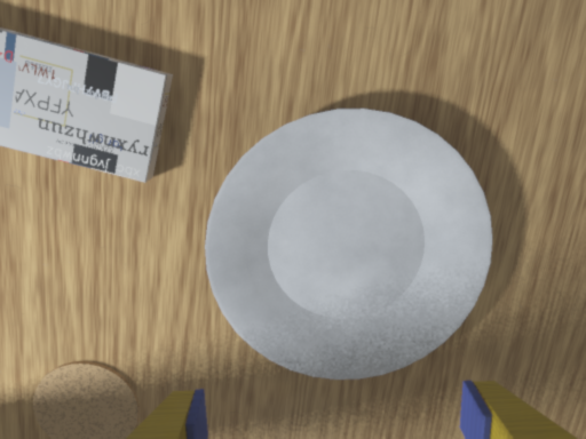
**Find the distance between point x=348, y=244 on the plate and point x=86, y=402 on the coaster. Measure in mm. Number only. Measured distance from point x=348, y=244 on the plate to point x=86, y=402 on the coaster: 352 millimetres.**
352

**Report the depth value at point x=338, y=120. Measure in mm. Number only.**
469

